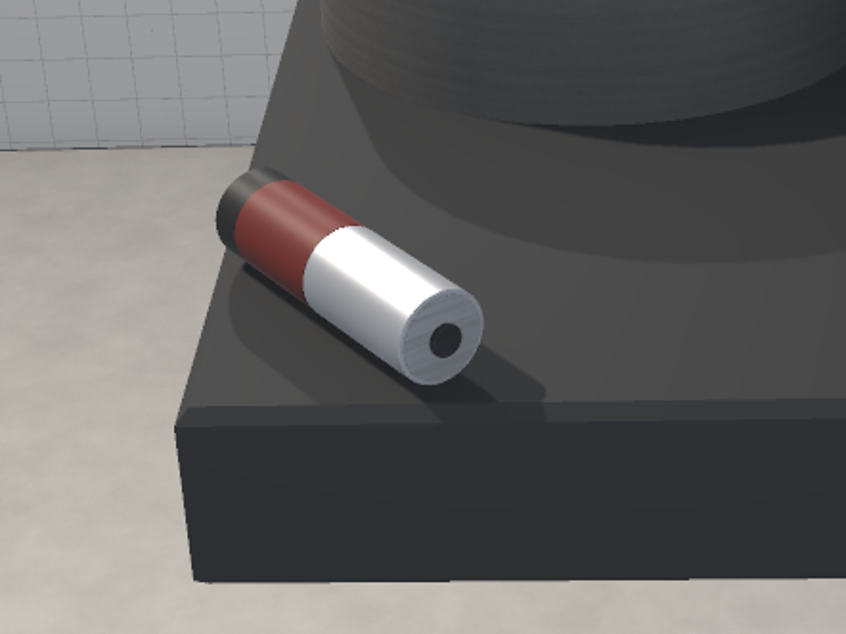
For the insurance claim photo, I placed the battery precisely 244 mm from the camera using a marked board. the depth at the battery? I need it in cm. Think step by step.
Depth = 24.4 cm, as given
No estimate is needed, so the answer is 24.4 cm.
